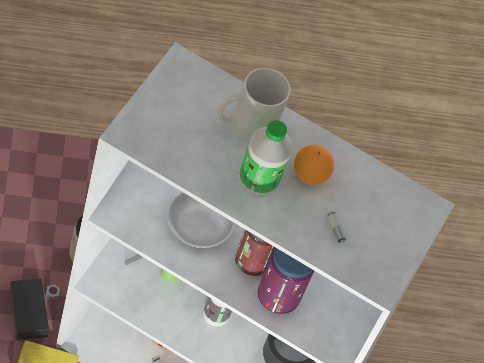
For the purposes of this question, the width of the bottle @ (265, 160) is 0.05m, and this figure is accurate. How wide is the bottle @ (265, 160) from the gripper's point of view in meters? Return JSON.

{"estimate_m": 0.05}

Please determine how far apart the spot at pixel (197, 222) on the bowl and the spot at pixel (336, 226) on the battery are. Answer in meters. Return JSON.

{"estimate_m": 0.26}

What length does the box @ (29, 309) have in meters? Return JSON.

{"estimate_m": 0.09}

